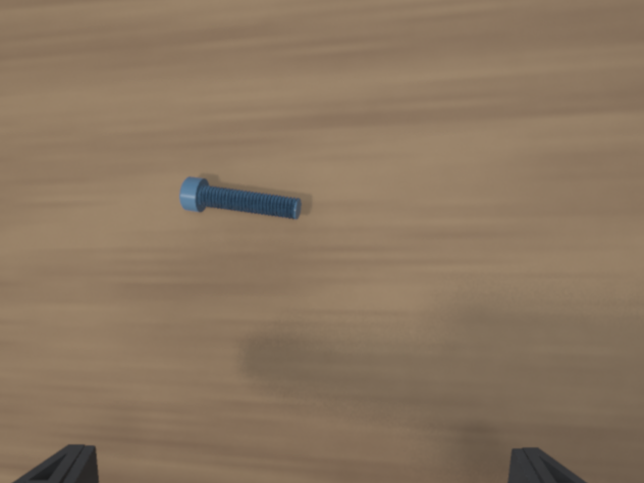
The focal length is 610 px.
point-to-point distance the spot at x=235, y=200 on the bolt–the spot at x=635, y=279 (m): 0.101
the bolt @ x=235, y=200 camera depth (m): 0.161
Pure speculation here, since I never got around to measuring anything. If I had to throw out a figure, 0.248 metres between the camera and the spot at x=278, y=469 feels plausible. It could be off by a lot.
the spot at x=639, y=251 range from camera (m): 0.147
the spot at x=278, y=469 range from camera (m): 0.177
